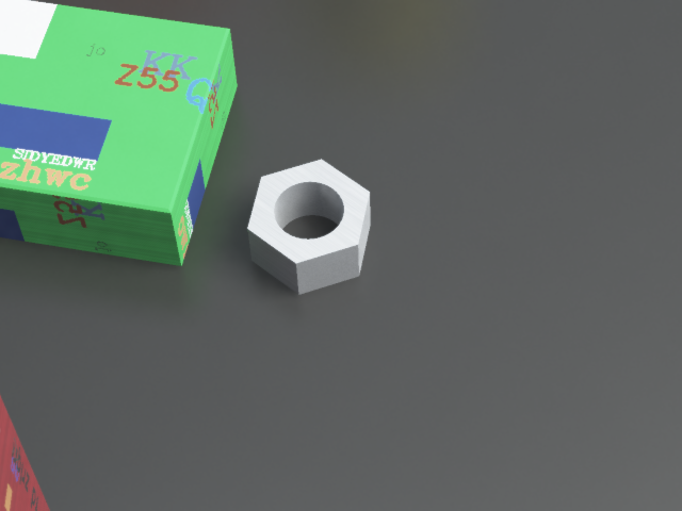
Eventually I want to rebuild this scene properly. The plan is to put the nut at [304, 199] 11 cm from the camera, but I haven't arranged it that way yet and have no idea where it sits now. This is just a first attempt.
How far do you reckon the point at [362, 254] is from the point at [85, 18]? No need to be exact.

~11 cm

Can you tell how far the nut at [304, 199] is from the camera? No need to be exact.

~47 cm

